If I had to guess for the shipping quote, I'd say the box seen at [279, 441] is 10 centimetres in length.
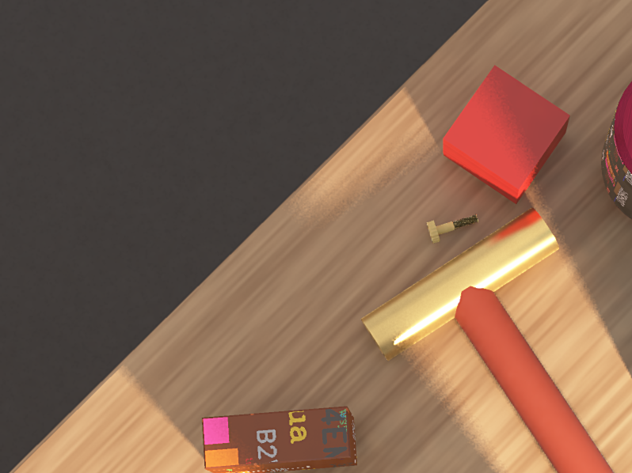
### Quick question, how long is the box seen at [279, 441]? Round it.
8 centimetres

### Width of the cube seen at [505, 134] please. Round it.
5 centimetres

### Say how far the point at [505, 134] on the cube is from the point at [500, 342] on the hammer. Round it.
11 centimetres

